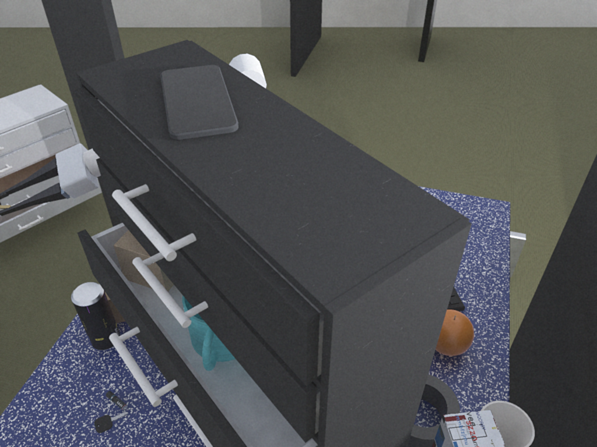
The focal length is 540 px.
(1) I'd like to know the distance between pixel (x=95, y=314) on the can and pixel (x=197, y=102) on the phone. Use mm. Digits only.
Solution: 490
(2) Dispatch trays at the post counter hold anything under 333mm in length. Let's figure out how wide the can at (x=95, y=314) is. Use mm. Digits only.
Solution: 50
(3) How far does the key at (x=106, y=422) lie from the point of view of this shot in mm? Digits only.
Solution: 875
